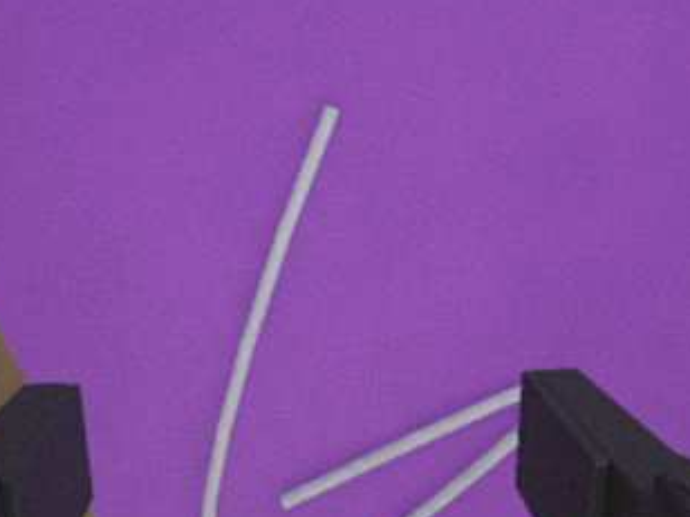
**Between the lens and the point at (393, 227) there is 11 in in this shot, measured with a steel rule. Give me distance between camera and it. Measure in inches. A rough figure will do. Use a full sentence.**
The camera is separated from the point at (393, 227) by 11 in.

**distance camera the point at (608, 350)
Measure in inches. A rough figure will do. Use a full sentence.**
The distance from the camera to the point at (608, 350) is 12 in.

